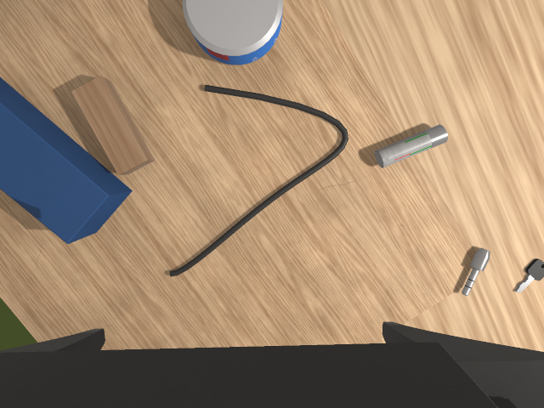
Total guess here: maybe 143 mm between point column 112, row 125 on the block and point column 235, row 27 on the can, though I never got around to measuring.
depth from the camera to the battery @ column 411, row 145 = 302 mm
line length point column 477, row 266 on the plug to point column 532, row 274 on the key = 66 mm
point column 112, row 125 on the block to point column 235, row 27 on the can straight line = 139 mm
